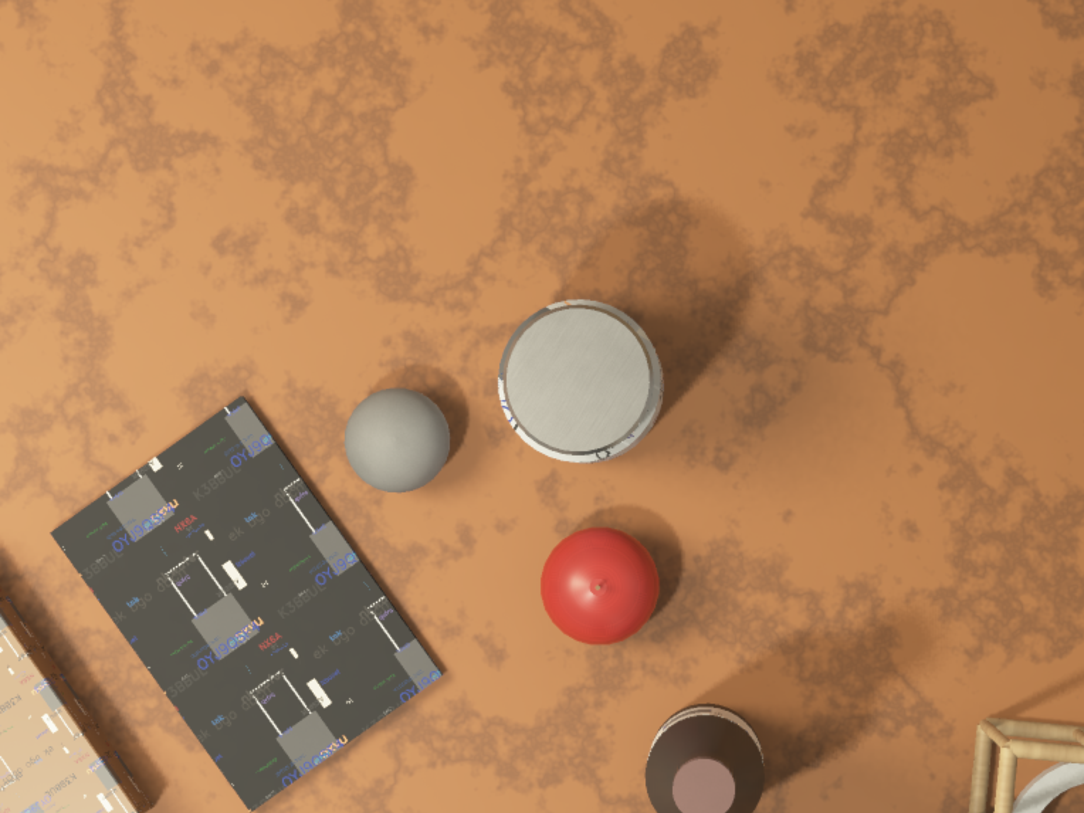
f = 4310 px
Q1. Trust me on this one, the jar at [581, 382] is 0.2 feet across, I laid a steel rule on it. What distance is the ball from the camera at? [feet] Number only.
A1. 5.3

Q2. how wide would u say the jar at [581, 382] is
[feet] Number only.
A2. 0.2

